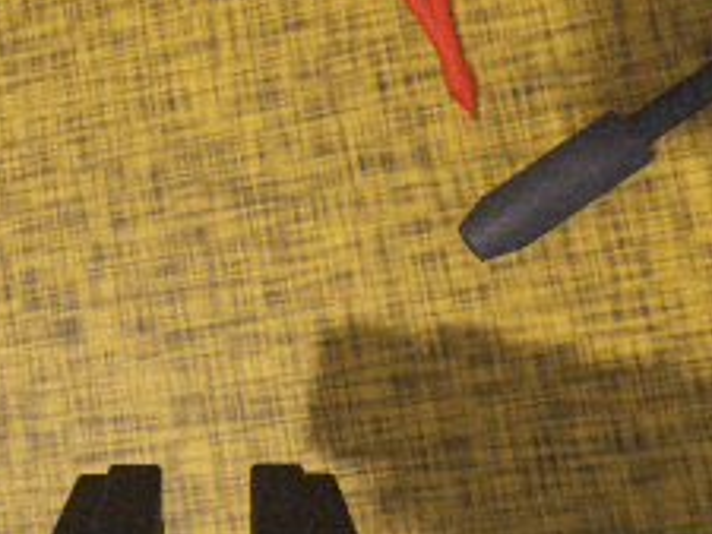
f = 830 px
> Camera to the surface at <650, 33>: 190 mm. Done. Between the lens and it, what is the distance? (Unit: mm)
190 mm
